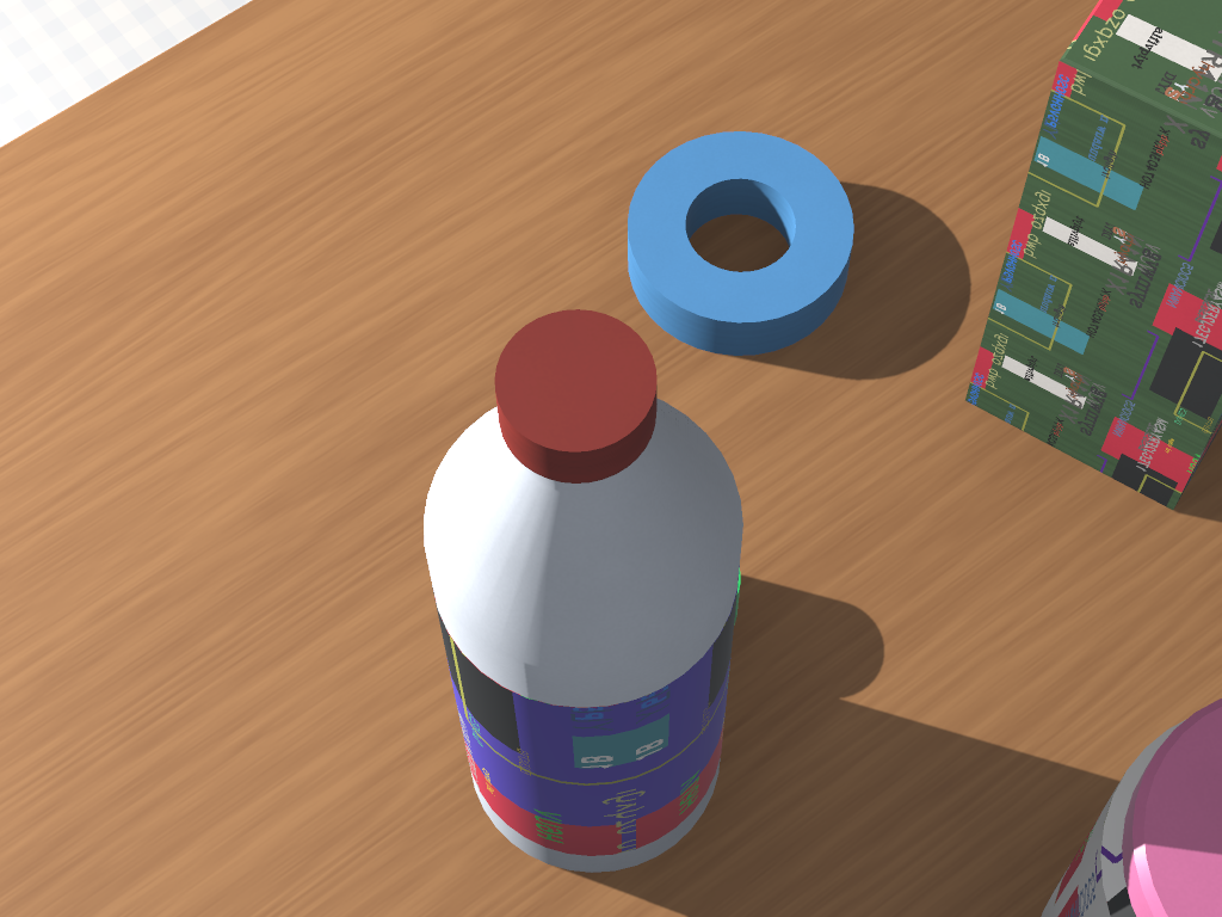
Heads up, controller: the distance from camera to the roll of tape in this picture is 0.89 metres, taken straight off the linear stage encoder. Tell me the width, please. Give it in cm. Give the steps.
Distance from the camera: about 89.0 cm (as stated)
Edges: (628, 243), (851, 243)
Size in the image = 851 - 628 = 223 px
Focal length: about 2220 px
Actual size = distance from the camera * size in the image / focal length = 89.0 * 223 / 2220 = 8.9 cm
